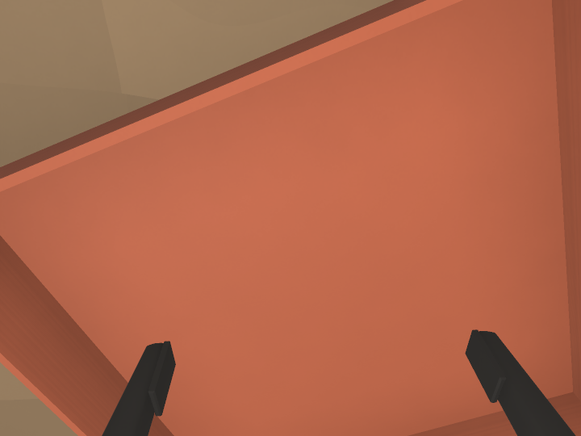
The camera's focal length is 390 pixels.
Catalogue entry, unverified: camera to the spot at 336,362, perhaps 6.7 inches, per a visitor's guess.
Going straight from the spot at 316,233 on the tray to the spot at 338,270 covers 0.7 inches.
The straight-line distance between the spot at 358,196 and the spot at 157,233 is 2.7 inches.
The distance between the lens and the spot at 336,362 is 6.5 inches.
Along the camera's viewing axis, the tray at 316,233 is 5.3 inches out.
